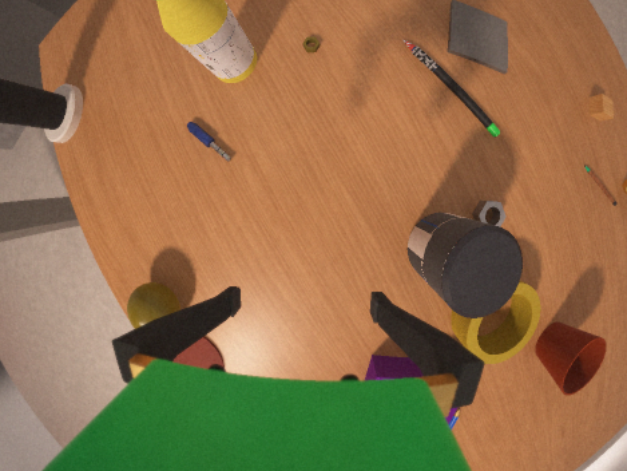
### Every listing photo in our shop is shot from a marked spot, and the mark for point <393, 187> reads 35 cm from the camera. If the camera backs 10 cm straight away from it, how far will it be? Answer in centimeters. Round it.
45 cm

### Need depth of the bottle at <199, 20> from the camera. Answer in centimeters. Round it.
Around 19 cm

